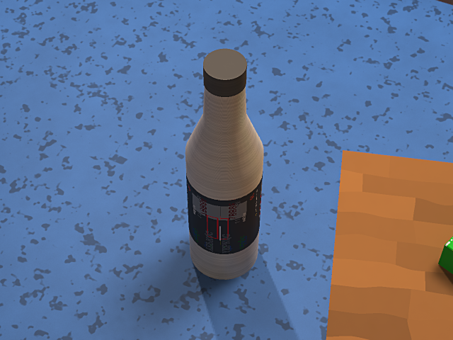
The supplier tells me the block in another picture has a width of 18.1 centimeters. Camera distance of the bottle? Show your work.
Real span: about 5.8 cm
Edge pixels: (185, 164), (262, 164)
Span in the image = 262 - 185 = 77 px
Focal length: about 900 px
Depth = focal length * real span / span in the image = 900 * 5.8 / 77 = 67.8 cm
